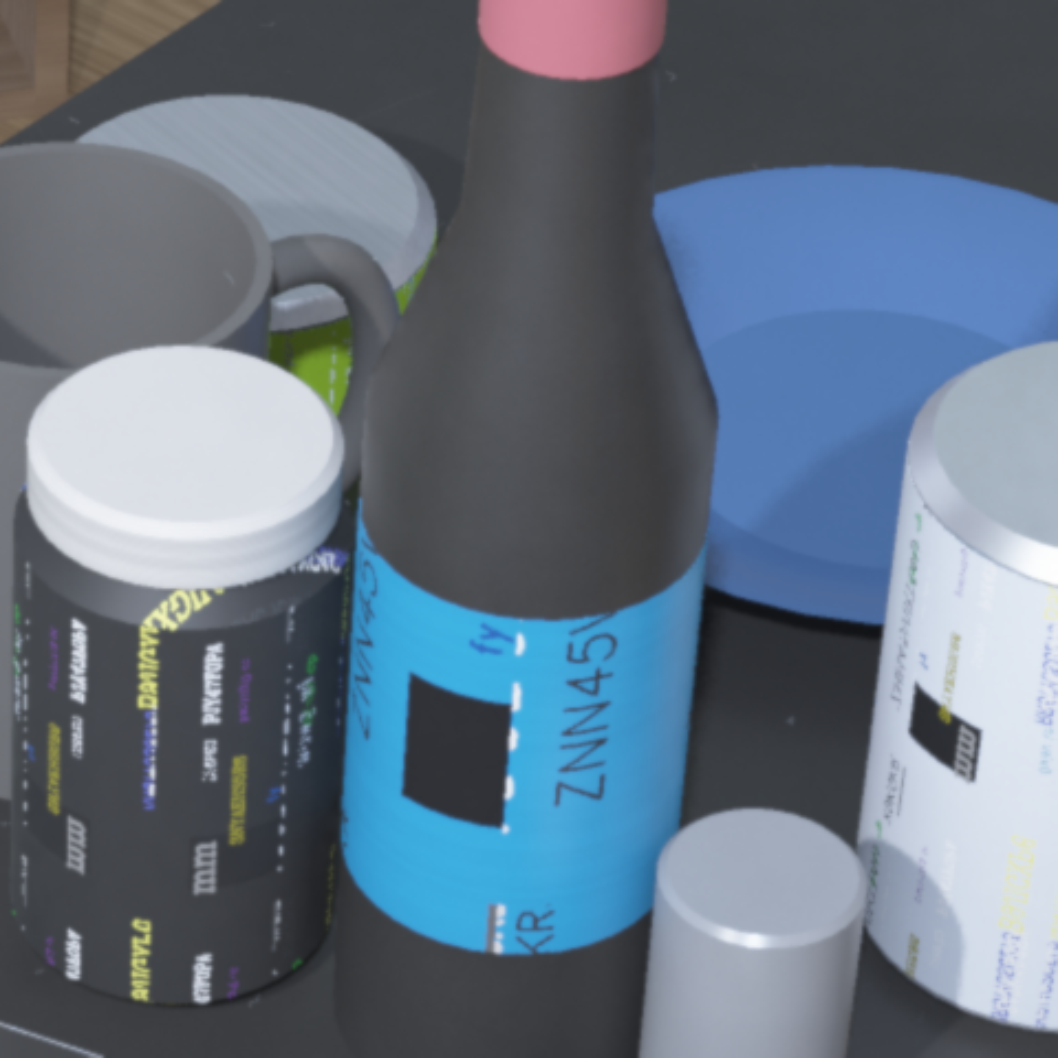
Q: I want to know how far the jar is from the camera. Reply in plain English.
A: 1.012 metres from the camera.
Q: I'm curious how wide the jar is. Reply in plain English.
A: I'd put it at 0.059 metres.
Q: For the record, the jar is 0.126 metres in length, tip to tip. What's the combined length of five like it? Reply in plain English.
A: That would be 0.63 metres.
